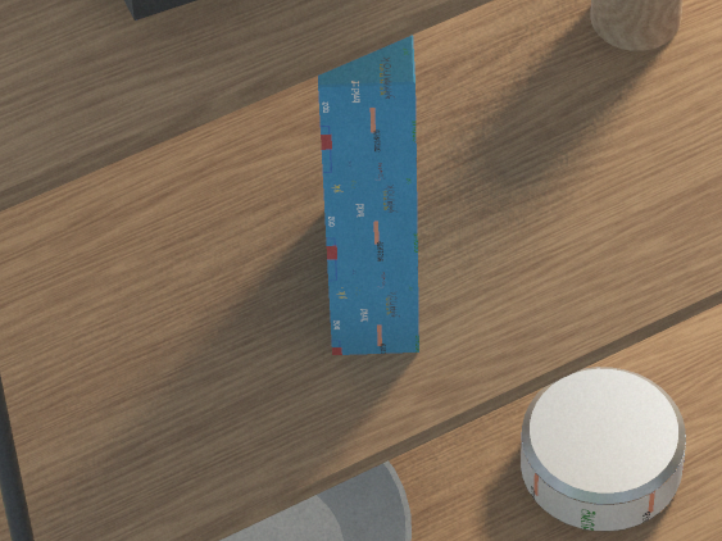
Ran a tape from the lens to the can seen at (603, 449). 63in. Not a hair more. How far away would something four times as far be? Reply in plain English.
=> Going by the figure you gave, it's 252in.
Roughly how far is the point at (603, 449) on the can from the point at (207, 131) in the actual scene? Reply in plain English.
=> From the point at (603, 449) on the can to the point at (207, 131) it is 11.9in.
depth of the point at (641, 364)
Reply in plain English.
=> Along the camera's viewing axis, the point at (641, 364) is 65.9in out.
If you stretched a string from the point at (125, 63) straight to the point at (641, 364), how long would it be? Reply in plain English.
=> Straight-line distance, the point at (125, 63) to the point at (641, 364): 24.8in.
